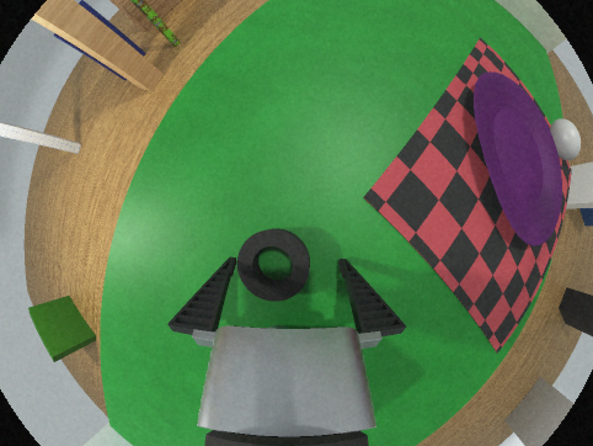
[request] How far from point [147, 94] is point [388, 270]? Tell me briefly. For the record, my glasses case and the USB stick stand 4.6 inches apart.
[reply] 63.3 inches
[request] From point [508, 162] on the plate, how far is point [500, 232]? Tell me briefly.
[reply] Approximately 3.3 inches.
